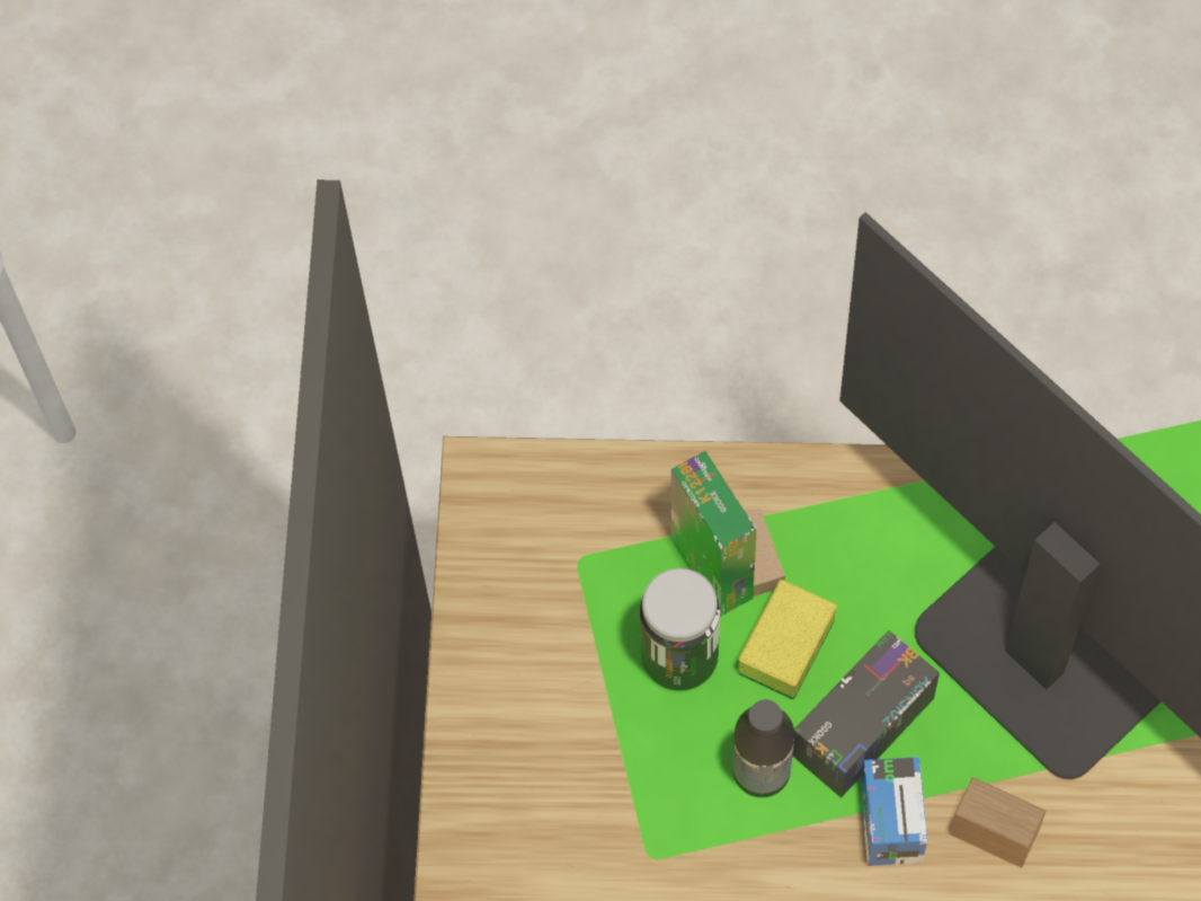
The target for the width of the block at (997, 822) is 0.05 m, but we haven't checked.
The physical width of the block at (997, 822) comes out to 0.08 m.
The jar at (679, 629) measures 0.07 m across.
